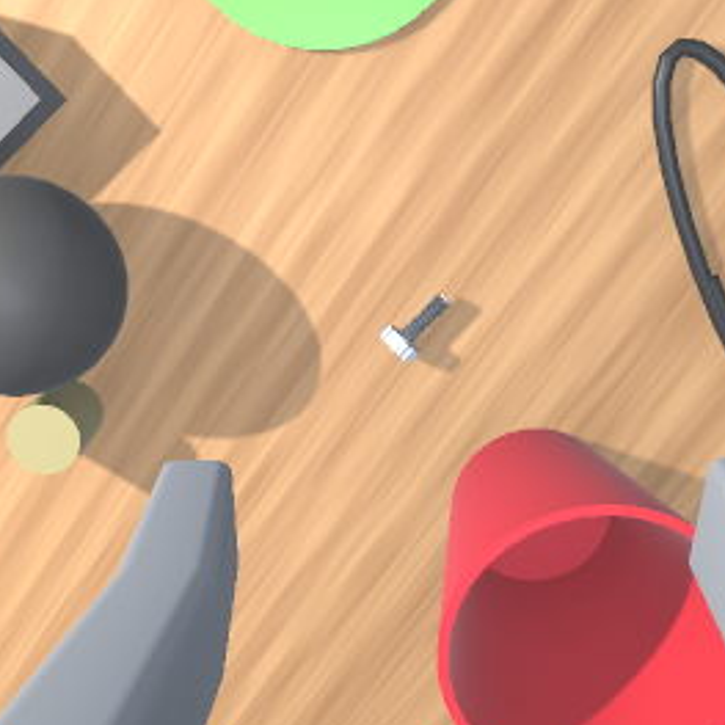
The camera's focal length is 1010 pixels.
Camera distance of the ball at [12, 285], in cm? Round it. 27 cm.
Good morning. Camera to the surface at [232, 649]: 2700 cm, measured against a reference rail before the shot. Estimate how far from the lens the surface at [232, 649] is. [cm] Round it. It looks closer to 37 cm, so I'd double-check that 2700 cm.
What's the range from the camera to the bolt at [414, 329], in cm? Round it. 33 cm.
